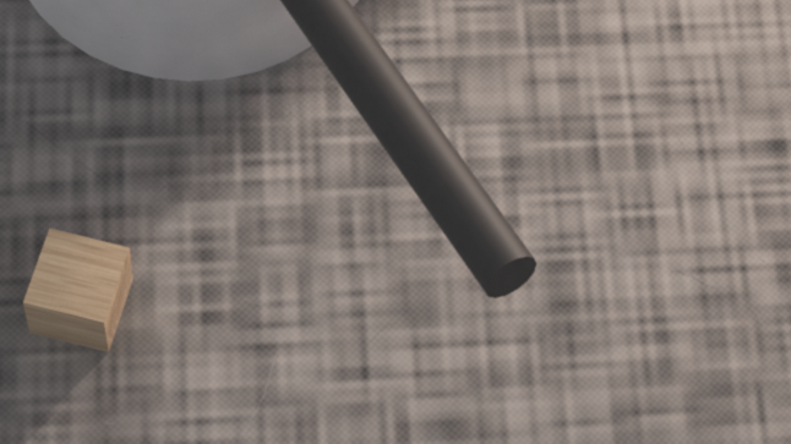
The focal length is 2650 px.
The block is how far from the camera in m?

about 1.03 m

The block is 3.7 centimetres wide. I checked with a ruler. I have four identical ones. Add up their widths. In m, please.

0.148 m

